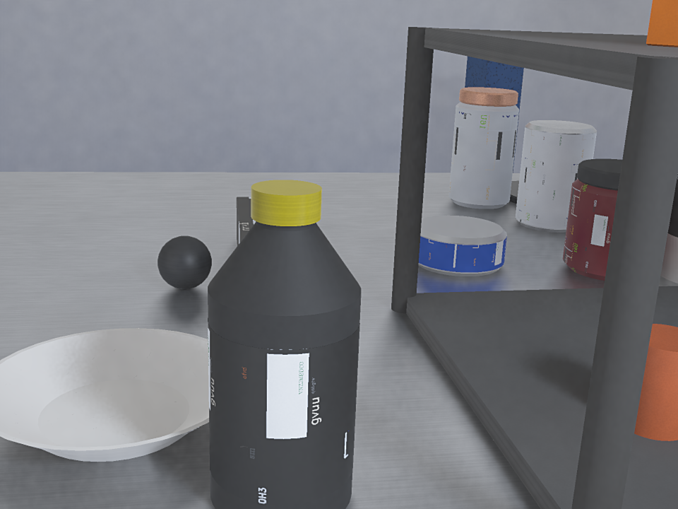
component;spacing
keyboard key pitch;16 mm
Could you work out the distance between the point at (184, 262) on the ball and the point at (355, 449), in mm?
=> roughly 254 mm
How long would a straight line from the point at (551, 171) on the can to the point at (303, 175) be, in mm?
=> roughly 369 mm
